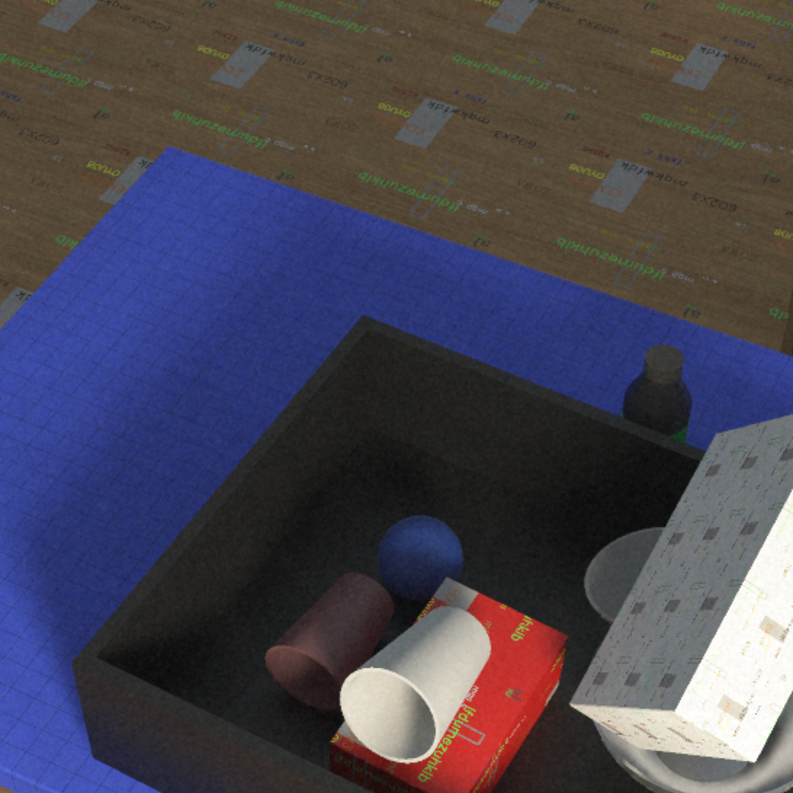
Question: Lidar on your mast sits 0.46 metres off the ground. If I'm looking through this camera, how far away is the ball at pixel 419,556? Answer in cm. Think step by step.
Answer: Physical span ~ 6.6 cm
Opposite edges: (385, 581), (454, 531)
Span in pixels = sqrt((454 - 385)**2 + (581 - 531)**2) = 85 px
Focal length ~ 1910 px
Distance = focal length * physical span / span in pixels = 1910 * 6.6 / 85 = 148.3 cm
